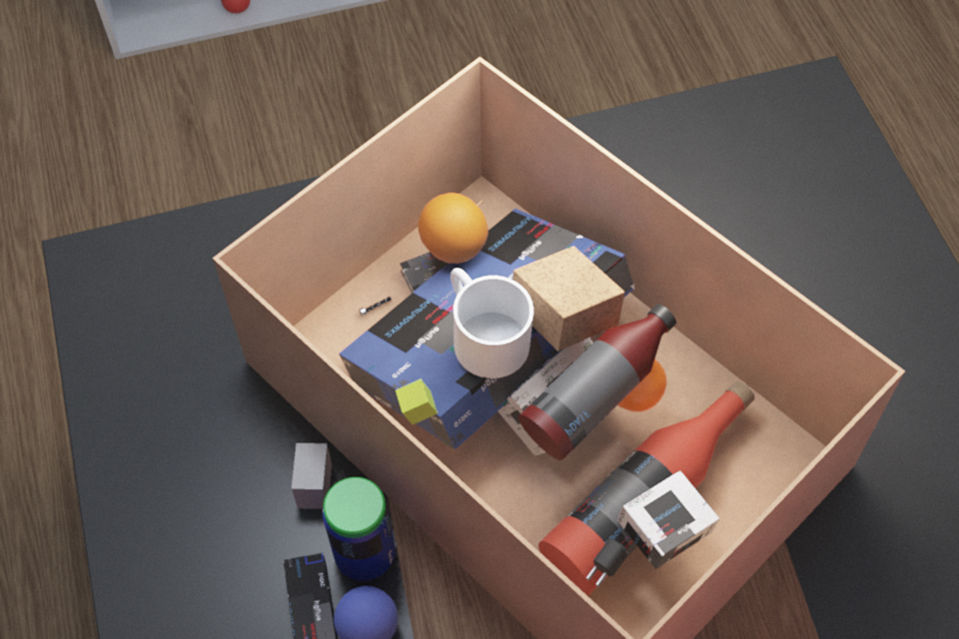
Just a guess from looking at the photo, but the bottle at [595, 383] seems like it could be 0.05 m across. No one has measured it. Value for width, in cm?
My estimate is 6 cm.
